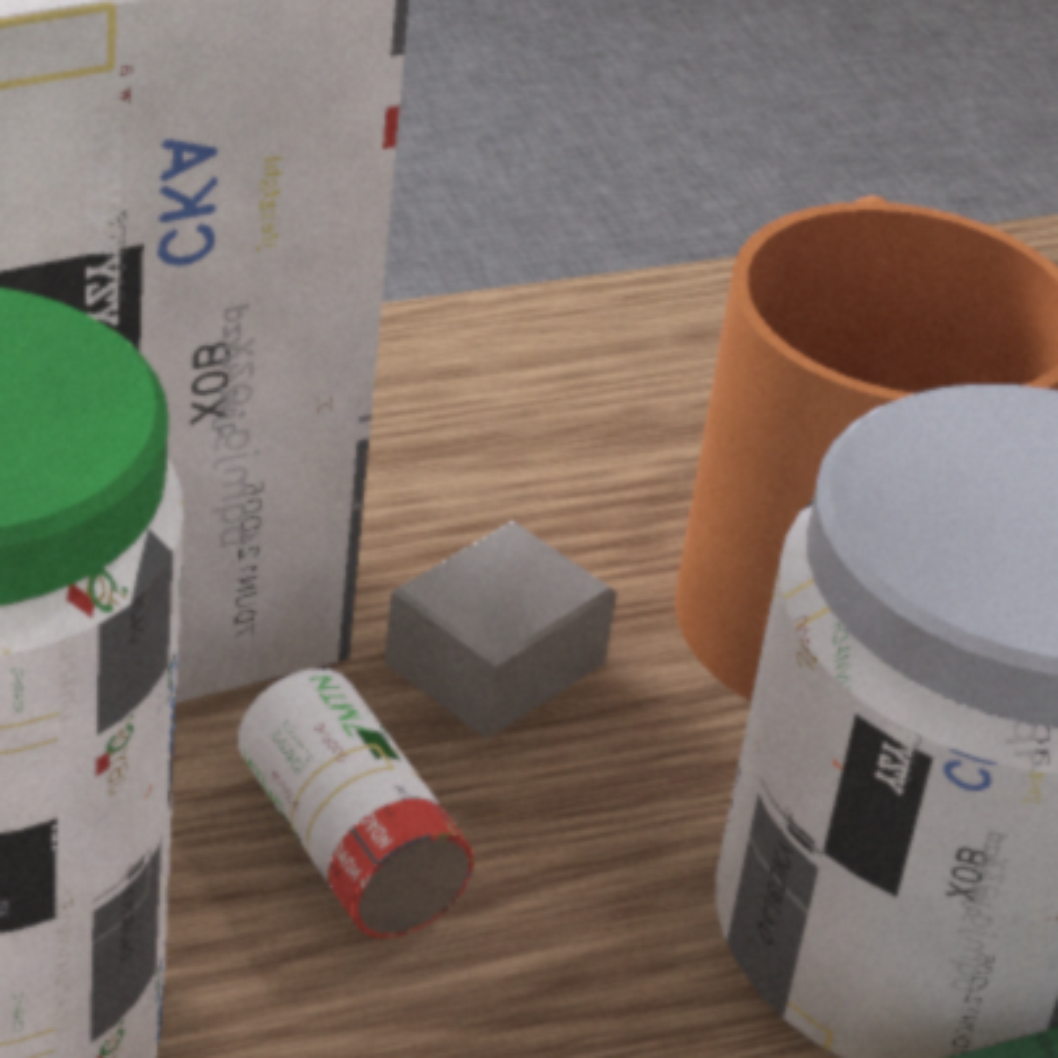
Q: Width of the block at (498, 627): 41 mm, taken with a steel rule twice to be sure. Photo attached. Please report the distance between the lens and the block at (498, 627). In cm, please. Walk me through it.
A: Real span ≈ 4.1 cm, as given
Edge pixels: (413, 681), (585, 571)
Apparent span = sqrt((585 - 413)^2 + (681 - 571)^2) = 204 px
Focal length ≈ 2860 px
Distance from the camera = focal length * real span / apparent span = 2860 * 4.1 / 204 = 57.5 cm
